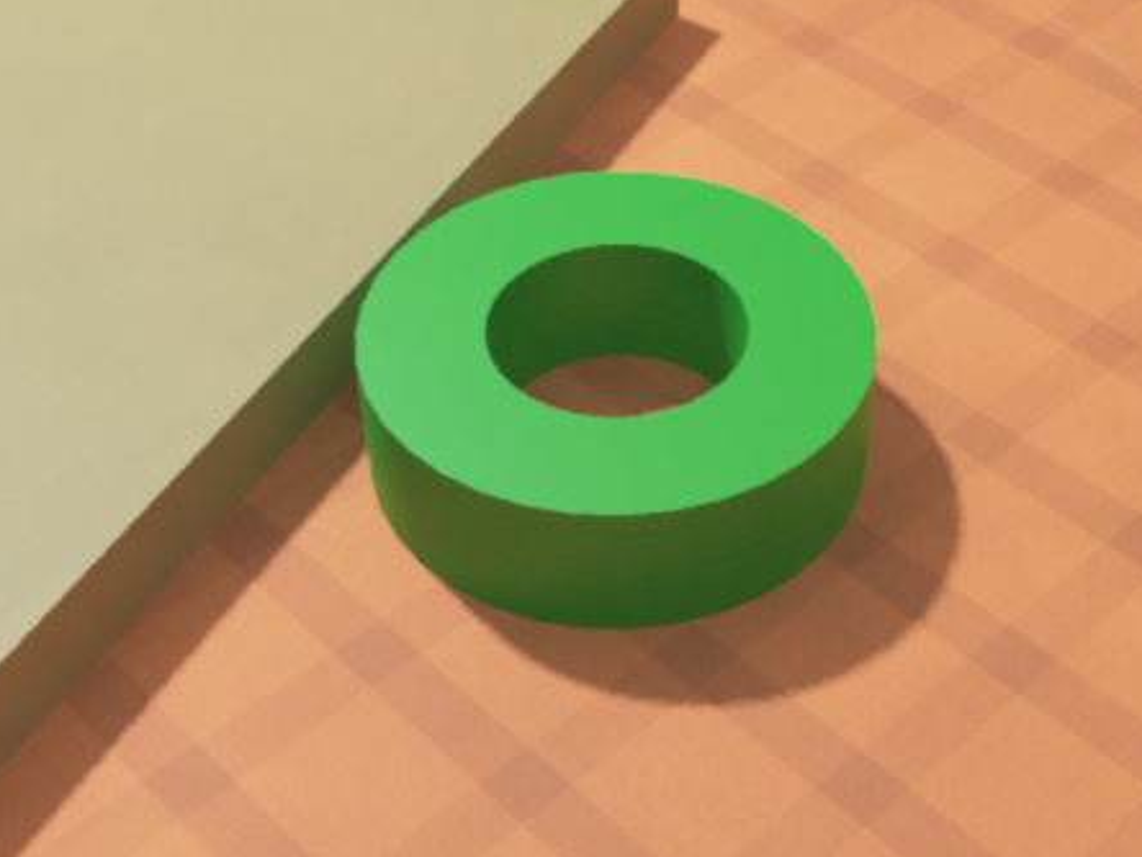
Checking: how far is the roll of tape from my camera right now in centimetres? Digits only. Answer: 23.6
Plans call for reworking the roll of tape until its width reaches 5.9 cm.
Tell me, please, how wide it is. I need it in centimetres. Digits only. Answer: 6
